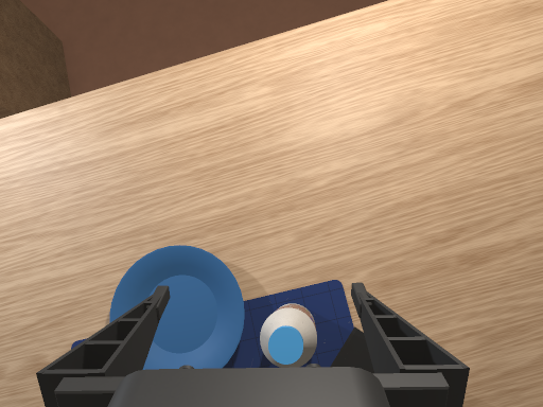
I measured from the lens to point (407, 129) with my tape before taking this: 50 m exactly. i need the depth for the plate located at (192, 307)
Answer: 47.5 cm
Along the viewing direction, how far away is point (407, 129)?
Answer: Roughly 50.1 cm. The 50 m figure must have the wrong number or unit.
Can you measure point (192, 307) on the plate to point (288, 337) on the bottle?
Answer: 19.1 cm
